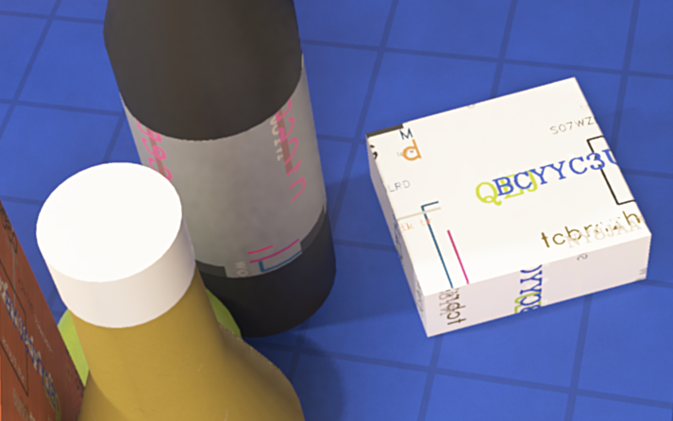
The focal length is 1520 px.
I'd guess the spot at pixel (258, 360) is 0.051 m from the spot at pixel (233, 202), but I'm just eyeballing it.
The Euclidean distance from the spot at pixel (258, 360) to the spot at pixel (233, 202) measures 0.132 m.
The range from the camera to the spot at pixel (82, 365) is 0.493 m.
